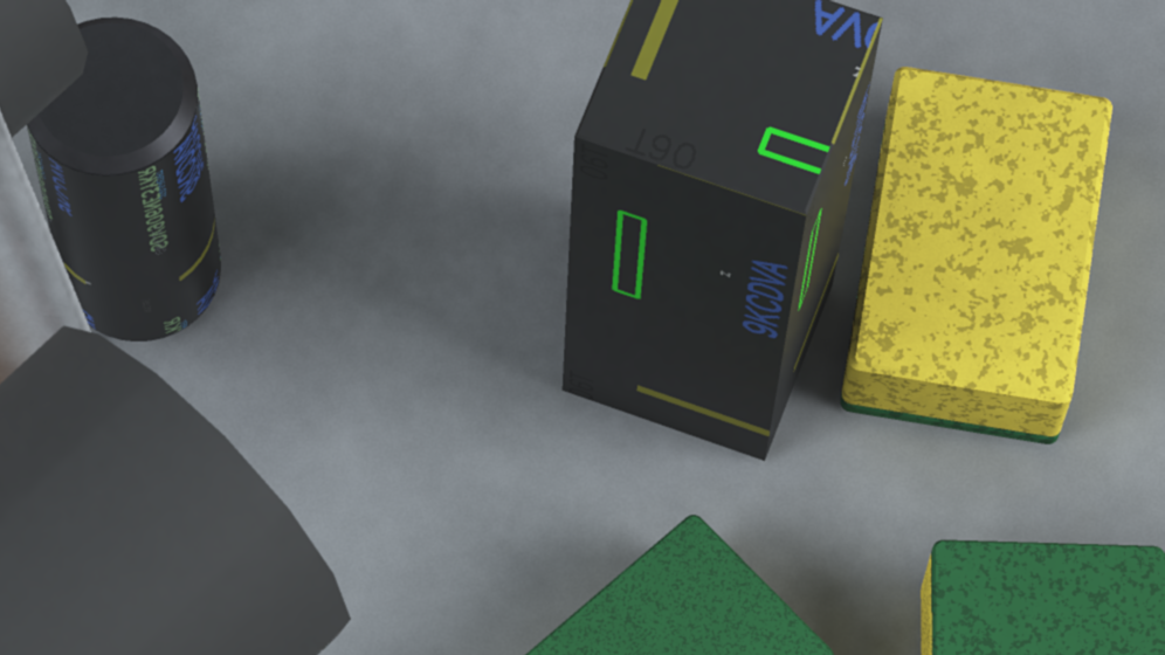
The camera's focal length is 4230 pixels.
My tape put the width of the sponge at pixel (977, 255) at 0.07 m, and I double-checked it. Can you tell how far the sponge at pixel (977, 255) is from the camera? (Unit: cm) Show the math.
Physical size ≈ 7.0 cm, as given
Endpoints: (867, 237), (1088, 272)
Size in the image = √((1088 - 867)² + (272 - 237)²) = 224 px
Depth = focal length · physical size / size in the image = 4230 · 7.0 / 224 = 132.2 cm
